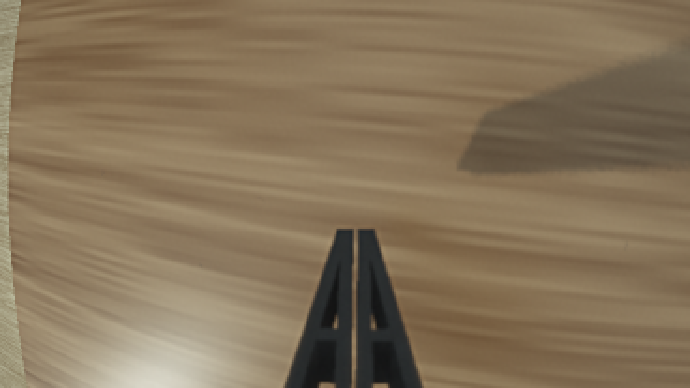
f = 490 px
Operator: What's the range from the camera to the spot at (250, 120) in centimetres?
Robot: around 14 cm
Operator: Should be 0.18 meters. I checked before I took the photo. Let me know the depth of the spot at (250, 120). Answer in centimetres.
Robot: 18 cm
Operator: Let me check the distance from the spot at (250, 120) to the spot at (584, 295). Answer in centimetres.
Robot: around 13.5 cm
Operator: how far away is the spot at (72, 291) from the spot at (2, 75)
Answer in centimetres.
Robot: around 171.8 cm
